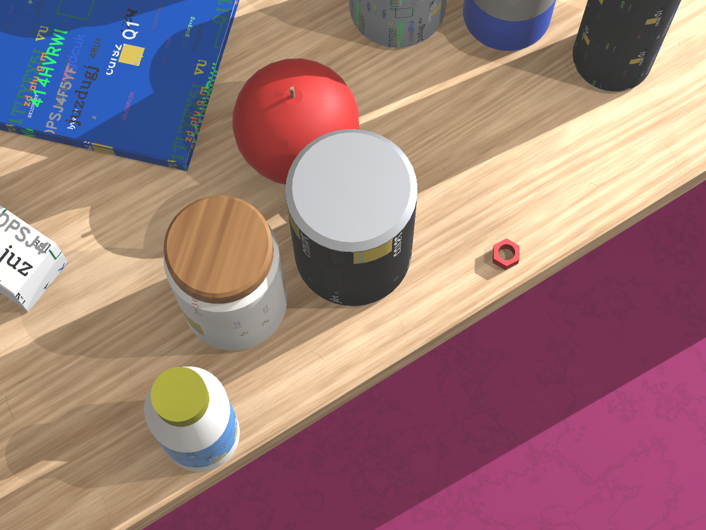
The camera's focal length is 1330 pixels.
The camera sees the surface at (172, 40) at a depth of 87.9 cm.
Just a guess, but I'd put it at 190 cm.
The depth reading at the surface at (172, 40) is 87.9 cm.
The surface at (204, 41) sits 87.8 cm from the camera.
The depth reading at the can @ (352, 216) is 73.2 cm.
